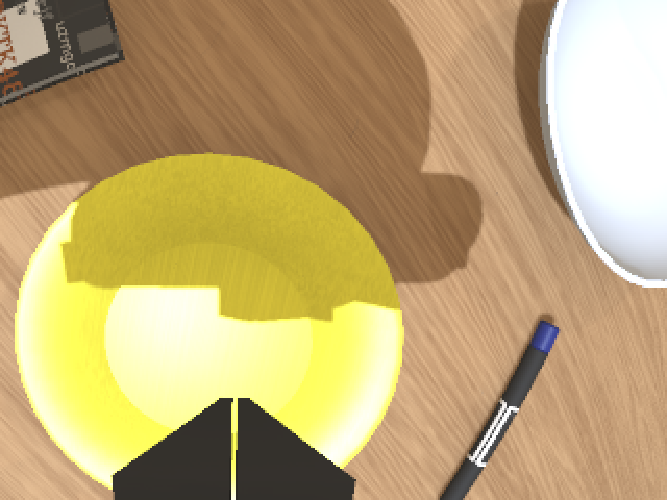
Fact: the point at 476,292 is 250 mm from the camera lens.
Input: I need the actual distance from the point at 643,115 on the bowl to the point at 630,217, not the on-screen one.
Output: 61 mm
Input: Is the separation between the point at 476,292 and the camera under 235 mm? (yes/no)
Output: no
